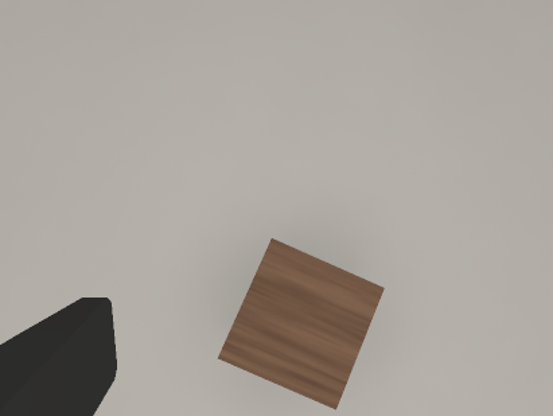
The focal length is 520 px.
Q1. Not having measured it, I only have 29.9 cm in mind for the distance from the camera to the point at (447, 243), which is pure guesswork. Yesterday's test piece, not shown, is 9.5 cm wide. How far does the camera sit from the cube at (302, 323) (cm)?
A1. 18.5 cm, roughly.

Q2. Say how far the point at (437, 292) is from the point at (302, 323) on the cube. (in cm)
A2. 7.8 cm or so.

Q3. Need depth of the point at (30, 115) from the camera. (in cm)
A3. It's about 23.5 cm away.

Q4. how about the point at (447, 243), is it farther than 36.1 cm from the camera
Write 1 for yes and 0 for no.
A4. 0

